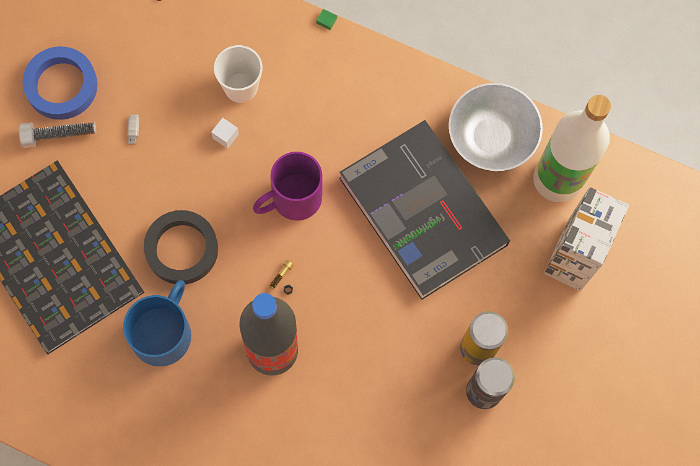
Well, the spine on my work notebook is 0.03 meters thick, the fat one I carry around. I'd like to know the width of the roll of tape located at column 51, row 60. around 0.11 meters
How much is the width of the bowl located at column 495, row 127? around 0.14 meters
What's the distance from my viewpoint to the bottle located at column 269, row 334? around 1.72 meters
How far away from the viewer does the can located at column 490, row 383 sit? around 1.79 meters
